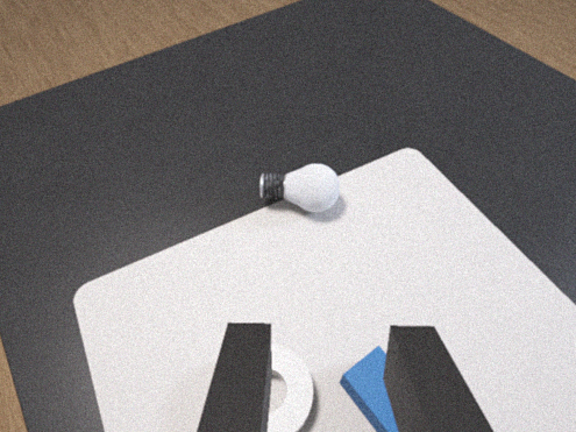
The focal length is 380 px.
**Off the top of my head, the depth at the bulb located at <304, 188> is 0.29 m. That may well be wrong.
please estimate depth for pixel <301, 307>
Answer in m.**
0.34 m

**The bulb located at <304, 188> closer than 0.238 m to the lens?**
No

